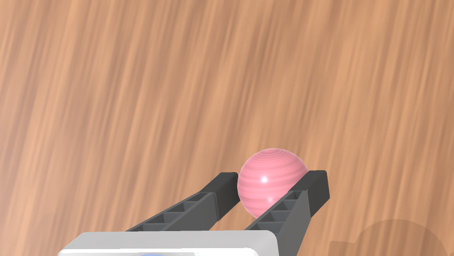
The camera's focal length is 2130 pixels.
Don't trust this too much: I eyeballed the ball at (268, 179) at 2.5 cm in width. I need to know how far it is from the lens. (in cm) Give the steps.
Physical size ≈ 3.5 cm
Endpoints: (241, 202), (291, 152)
Size in the image = √((291 − 241)² + (202 − 152)²) = 71 px
Distance = focal length × physical size / size in the image = 2130 × 3.5 / 71 = 105.0 cm
